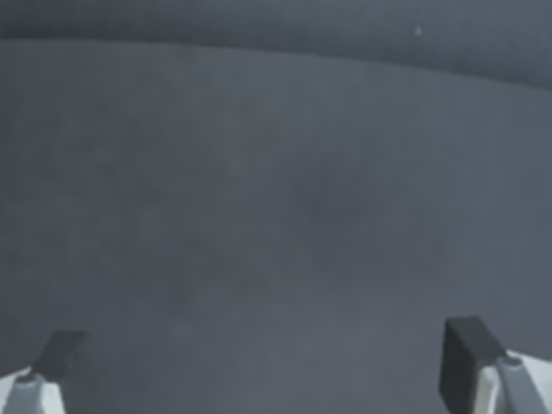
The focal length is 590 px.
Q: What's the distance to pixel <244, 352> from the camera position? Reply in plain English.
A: Measured from the camera, pixel <244, 352> is 19.1 cm away.
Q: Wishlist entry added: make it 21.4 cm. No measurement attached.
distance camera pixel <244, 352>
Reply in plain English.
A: Seen from the camera, pixel <244, 352> lies at a depth of 19.1 cm.
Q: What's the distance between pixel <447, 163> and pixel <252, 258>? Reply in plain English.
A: Straight-line distance, pixel <447, 163> to pixel <252, 258>: 6.7 cm.
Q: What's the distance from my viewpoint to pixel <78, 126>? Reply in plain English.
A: The distance between the lens and pixel <78, 126> is 17.2 cm.
